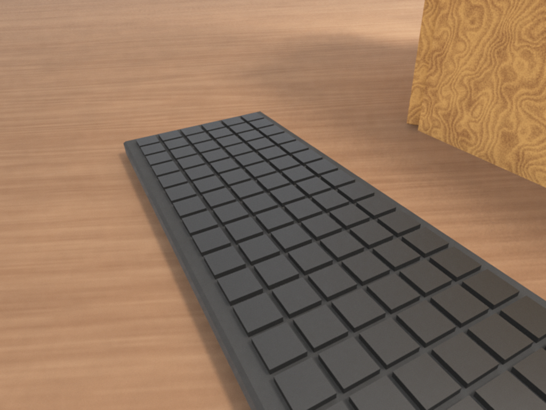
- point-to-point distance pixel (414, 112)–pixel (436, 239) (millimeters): 191
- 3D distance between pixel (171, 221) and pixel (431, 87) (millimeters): 242
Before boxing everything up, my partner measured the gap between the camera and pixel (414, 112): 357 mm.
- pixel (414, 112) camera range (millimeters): 357
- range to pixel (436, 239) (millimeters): 201
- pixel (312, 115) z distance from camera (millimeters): 400
